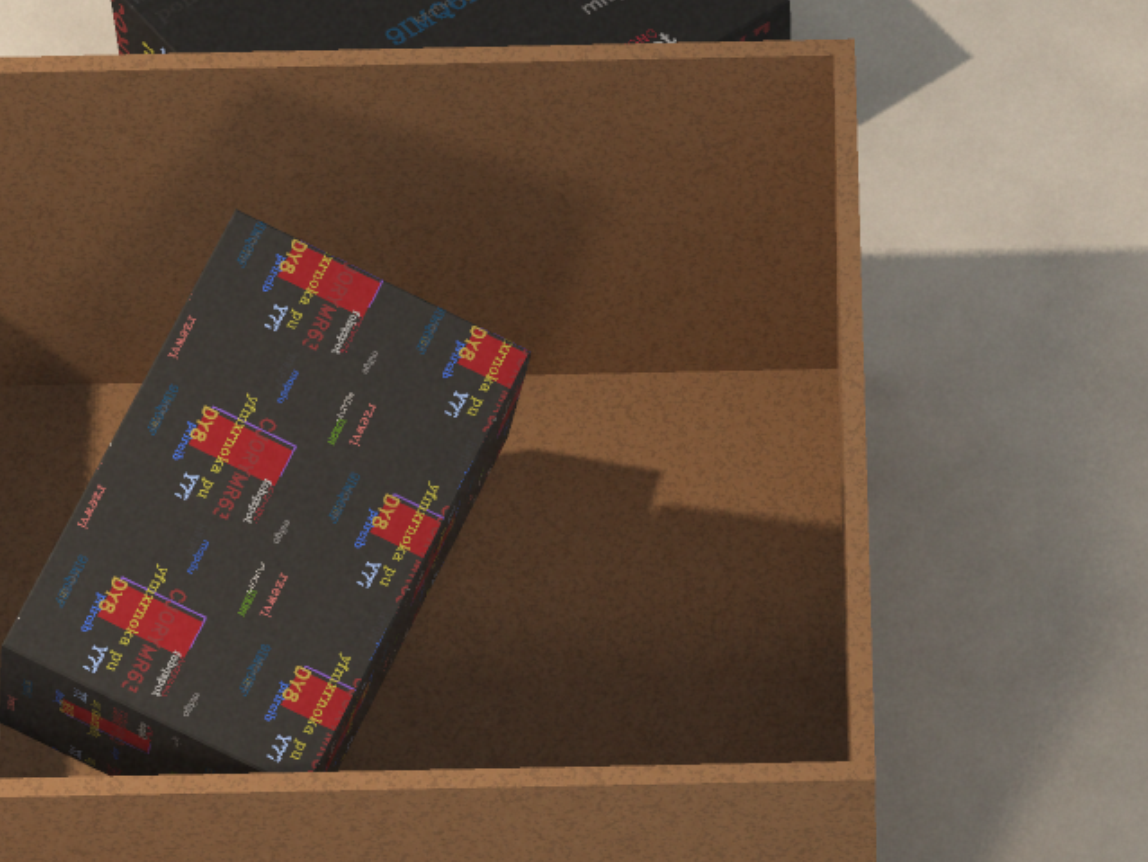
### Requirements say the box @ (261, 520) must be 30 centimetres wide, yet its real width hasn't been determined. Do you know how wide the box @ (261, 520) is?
11 centimetres.

